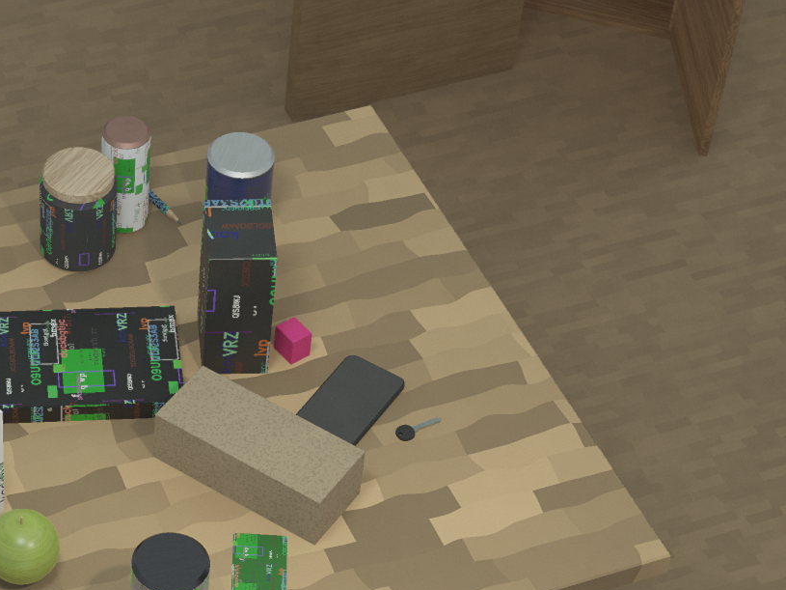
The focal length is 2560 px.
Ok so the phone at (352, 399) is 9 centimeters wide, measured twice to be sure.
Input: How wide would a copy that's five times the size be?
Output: That comes to 45 centimeters.
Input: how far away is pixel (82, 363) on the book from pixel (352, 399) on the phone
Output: It comes to 37 centimeters.
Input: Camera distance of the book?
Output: It's 351 centimeters away.
